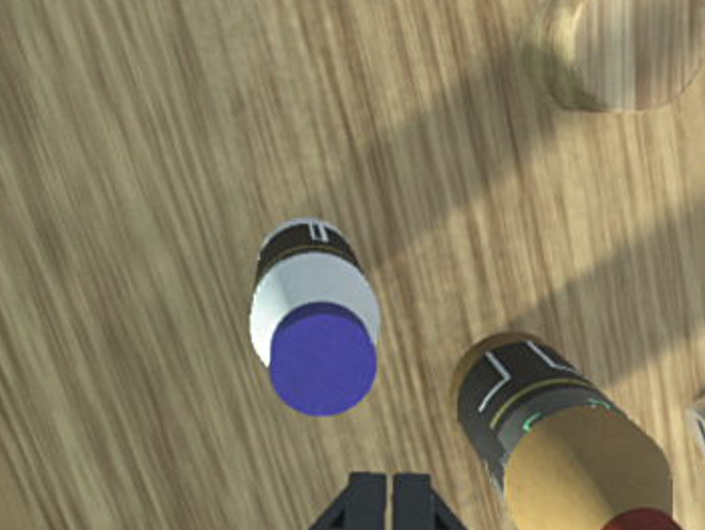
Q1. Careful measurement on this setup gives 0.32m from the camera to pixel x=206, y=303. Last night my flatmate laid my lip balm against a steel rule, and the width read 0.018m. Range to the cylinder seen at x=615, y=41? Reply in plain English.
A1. Depth: 0.254m.

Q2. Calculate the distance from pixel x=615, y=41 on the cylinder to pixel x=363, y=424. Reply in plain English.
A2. Straight line: 0.2m.

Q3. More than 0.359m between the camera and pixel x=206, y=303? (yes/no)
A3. no

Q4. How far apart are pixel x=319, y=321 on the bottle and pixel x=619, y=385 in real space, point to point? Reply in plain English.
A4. It comes to 0.215m.

